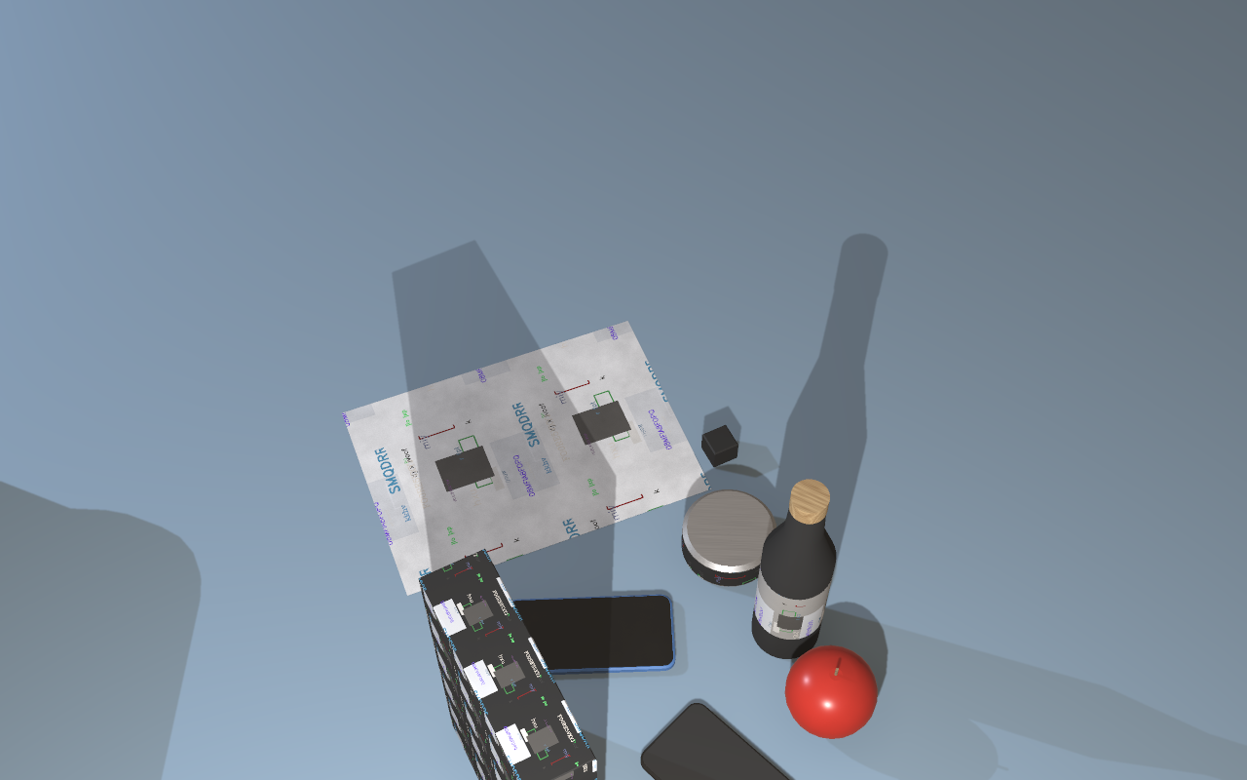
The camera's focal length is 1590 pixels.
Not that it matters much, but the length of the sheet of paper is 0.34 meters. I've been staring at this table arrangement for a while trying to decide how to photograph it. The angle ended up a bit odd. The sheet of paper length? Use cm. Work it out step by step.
Physical span ≈ 34.0 cm (your figure)
There's nothing to calculate: the length is 34.0 cm.
